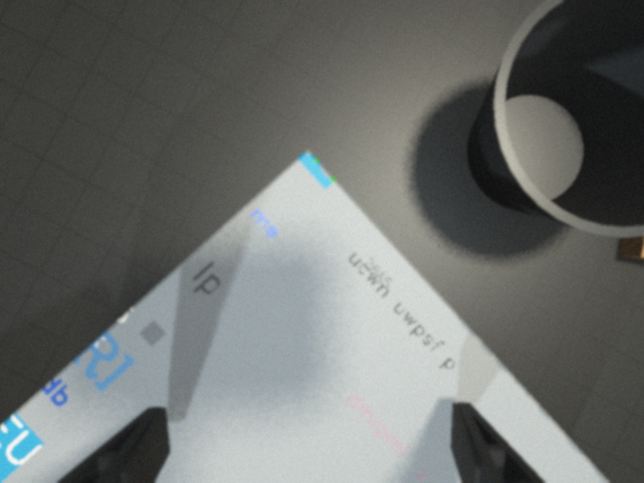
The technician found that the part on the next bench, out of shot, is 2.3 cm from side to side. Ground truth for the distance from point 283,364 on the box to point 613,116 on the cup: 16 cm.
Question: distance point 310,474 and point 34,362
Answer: About 15.2 cm.

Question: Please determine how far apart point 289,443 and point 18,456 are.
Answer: About 7.1 cm.

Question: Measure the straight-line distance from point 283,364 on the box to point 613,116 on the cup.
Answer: 16 cm.

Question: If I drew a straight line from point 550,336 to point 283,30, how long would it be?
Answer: About 17.8 cm.

